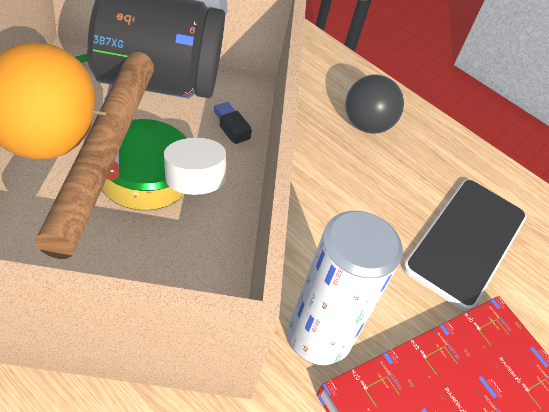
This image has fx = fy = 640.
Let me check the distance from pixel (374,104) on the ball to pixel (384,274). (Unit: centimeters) roughly 27.3 cm
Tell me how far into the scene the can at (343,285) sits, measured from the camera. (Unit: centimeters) That's 41.1 cm.
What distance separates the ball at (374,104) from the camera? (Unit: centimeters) Somewhere near 63.3 cm.
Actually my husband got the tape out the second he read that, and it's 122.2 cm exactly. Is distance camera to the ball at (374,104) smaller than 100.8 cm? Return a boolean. false
